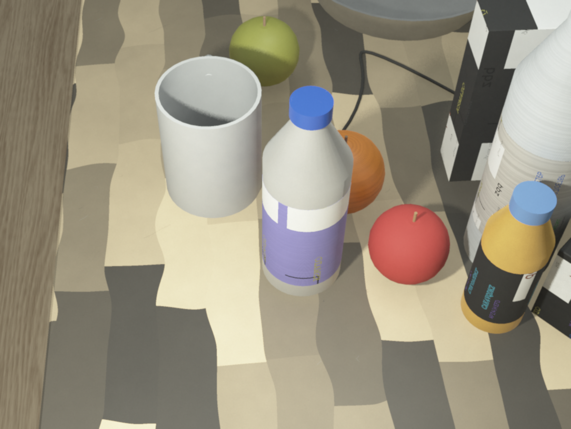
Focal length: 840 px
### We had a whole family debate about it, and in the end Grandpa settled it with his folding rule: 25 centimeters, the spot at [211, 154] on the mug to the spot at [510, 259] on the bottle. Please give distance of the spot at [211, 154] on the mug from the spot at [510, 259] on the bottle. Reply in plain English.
Straight line: 25 centimeters.

